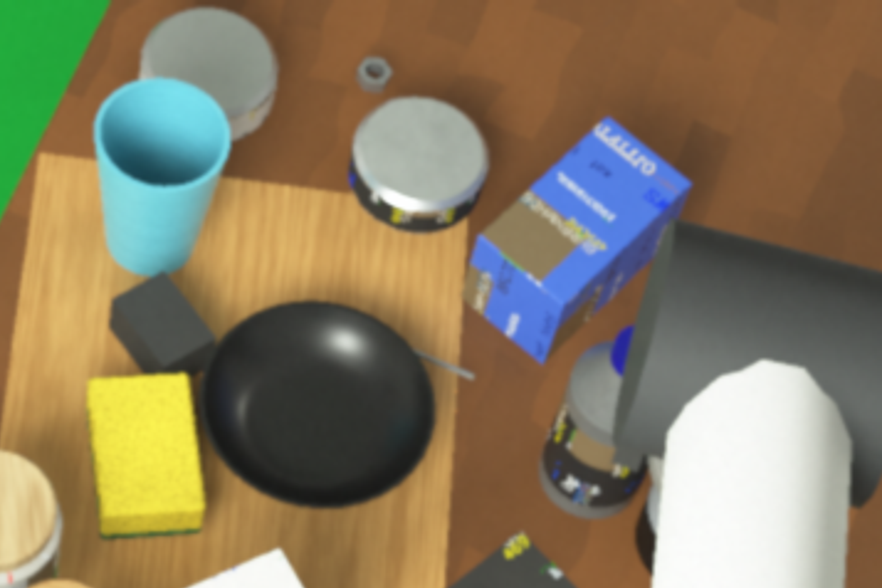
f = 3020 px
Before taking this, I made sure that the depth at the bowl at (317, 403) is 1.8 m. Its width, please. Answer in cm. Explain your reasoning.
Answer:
Distance ≈ 180.0 cm, as given
Opposite edges: (201, 405), (436, 405)
Apparent size = 436 - 201 = 235 px
Actual size = distance · apparent size / focal length = 180.0 · 235 / 3020 = 14.0 cm
